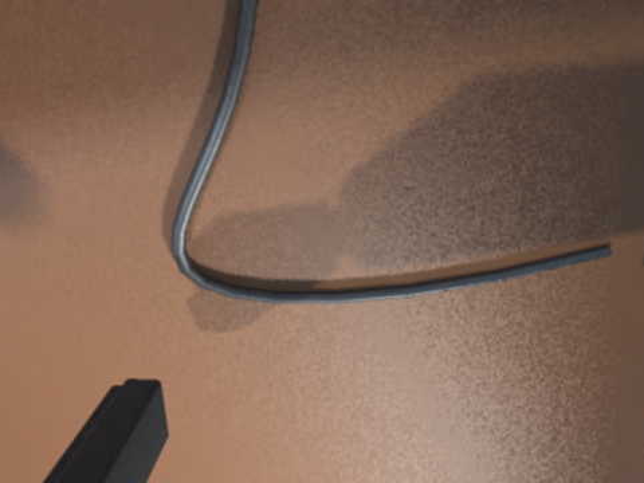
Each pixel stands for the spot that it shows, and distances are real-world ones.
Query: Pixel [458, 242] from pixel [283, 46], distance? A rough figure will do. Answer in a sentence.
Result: Between pixel [458, 242] and pixel [283, 46], the distance is 7 centimeters.
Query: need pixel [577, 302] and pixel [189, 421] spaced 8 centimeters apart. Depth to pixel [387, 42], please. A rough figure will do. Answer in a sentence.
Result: The scene depth at pixel [387, 42] is 10 centimeters.
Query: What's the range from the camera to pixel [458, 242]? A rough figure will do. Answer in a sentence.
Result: Pixel [458, 242] sits 14 centimeters from the camera.
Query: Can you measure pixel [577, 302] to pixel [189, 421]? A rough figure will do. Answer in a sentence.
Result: From pixel [577, 302] to pixel [189, 421] it is 13 centimeters.
